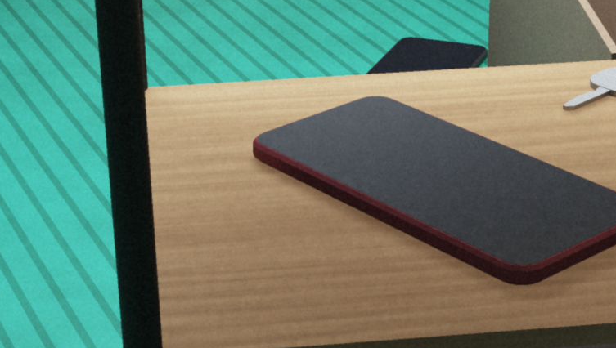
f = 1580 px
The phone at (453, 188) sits 24.5 inches from the camera.
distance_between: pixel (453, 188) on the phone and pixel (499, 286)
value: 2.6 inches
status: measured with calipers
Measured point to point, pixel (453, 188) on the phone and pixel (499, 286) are 2.6 inches apart.
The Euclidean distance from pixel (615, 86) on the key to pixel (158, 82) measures 23.6 inches.
